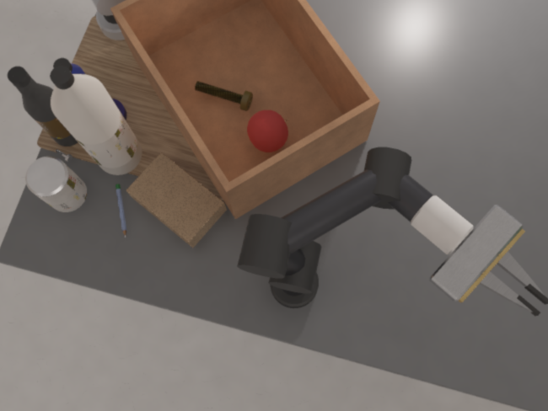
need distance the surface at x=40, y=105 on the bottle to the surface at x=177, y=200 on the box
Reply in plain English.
28 cm or so.
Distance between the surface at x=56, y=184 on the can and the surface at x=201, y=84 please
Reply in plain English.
About 33 cm, straight-line.
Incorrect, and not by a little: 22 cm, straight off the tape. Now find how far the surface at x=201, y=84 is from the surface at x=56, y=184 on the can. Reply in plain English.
It comes to 22 cm.
